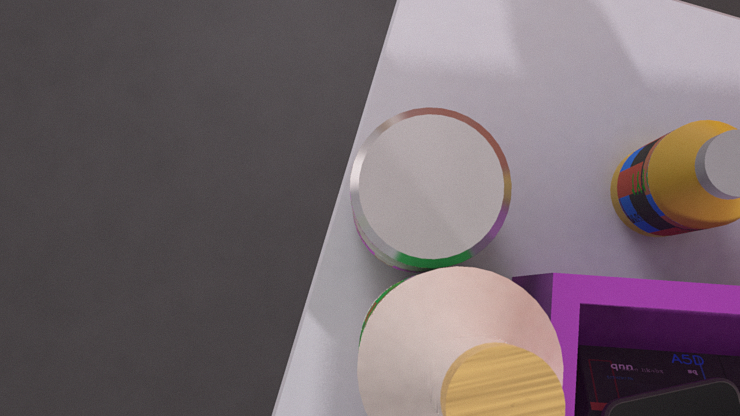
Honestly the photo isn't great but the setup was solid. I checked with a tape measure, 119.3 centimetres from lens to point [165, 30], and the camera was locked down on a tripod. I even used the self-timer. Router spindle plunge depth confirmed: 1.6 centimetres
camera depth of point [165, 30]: 119.3 centimetres
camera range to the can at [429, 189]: 43.9 centimetres
